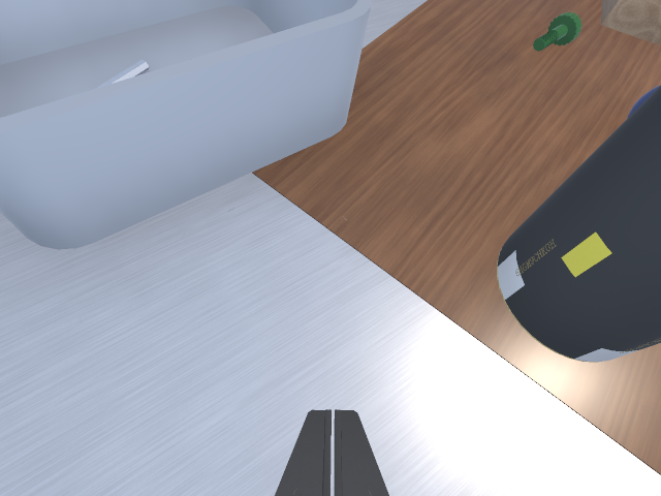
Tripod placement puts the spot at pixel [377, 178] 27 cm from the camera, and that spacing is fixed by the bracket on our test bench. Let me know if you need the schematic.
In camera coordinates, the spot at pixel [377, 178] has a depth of 27 cm.
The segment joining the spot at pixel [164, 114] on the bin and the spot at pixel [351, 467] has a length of 16.4 cm.
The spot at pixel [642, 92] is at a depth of 35.5 cm.
